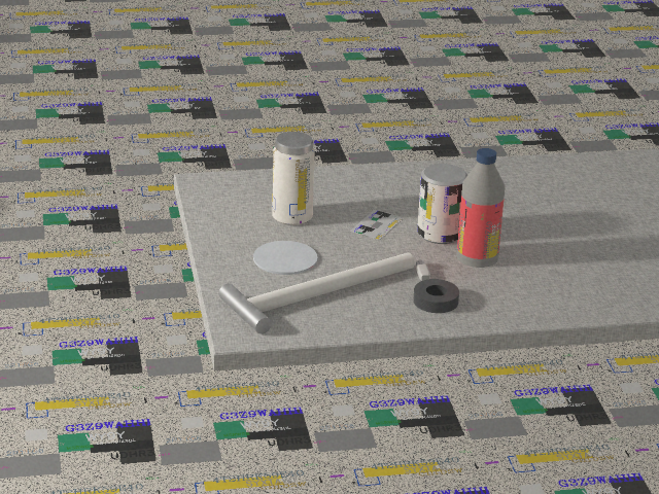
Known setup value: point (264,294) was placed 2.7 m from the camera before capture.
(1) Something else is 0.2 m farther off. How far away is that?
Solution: 2.9 m.
